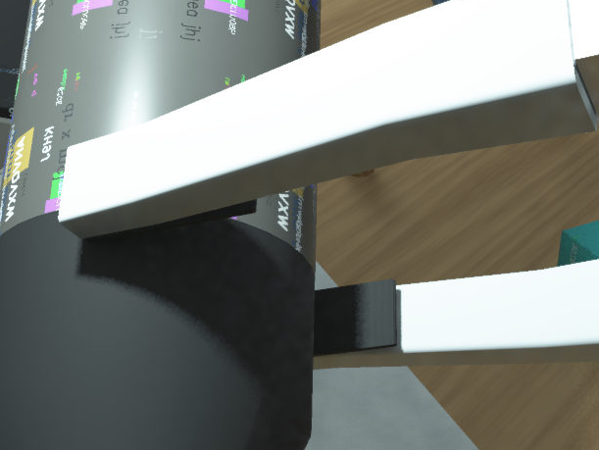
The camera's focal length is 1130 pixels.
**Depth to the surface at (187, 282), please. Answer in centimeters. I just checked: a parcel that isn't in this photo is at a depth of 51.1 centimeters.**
~22.7 centimeters

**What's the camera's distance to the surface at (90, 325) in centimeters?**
~22.2 centimeters

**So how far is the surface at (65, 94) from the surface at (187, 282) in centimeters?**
~5.5 centimeters

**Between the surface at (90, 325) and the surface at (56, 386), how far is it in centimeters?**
~1.3 centimeters

